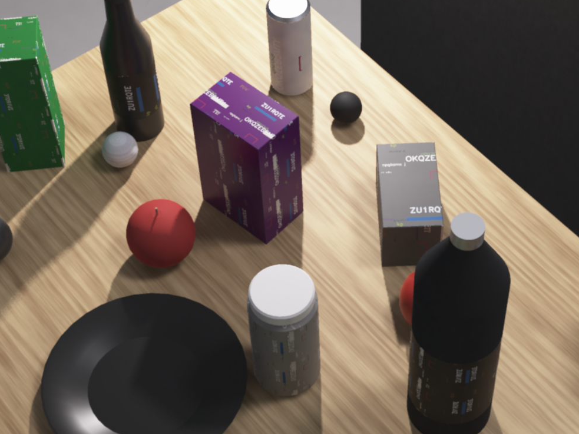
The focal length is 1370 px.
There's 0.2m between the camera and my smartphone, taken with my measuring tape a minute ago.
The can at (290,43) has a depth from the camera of 1.63m.
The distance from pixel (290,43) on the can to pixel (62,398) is 0.5m.
